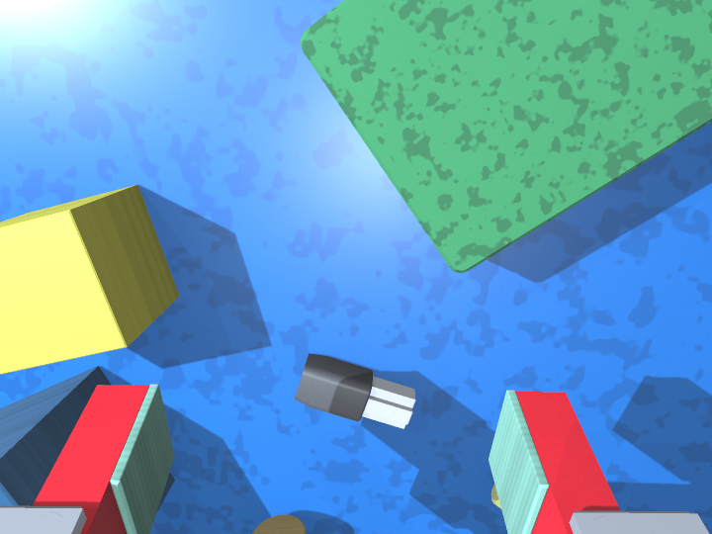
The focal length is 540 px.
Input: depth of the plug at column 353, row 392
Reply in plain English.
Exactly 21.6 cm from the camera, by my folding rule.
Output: From what you told me, 21.6 cm.
